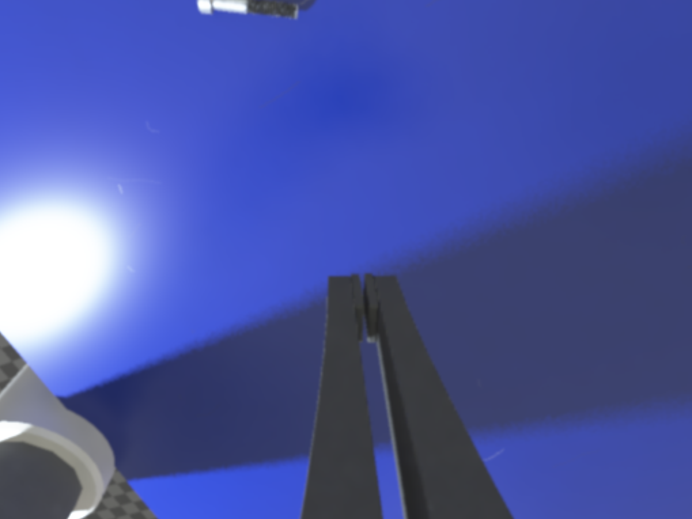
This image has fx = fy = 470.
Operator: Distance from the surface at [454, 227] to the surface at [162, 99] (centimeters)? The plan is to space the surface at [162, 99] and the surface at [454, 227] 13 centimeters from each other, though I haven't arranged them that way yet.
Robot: about 15 centimeters
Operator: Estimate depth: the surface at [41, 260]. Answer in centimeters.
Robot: about 23 centimeters
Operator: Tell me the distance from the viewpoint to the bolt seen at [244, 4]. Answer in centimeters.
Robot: about 18 centimeters
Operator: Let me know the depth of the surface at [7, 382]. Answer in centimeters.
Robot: about 144 centimeters
